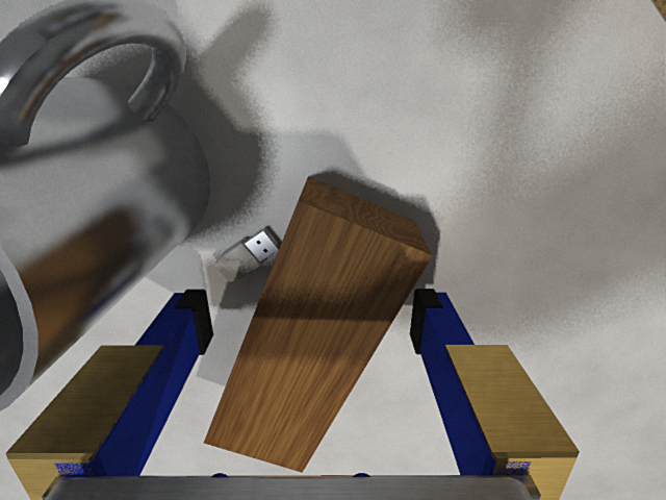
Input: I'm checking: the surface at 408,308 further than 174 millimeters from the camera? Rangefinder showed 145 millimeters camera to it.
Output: no
